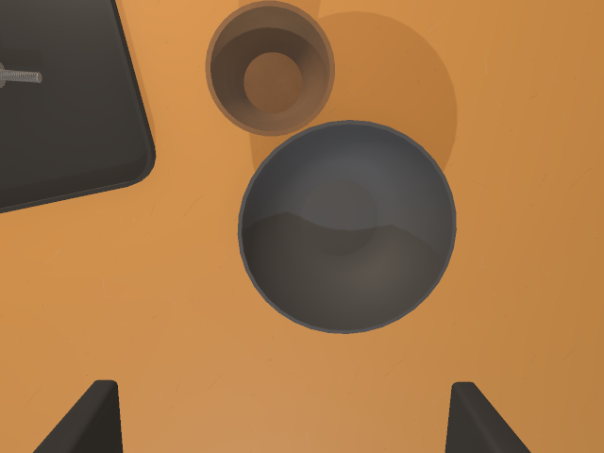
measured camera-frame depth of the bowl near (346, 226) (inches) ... 16.1
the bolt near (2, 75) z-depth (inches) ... 14.1
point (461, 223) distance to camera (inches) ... 16.4
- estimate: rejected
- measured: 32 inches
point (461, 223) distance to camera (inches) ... 32
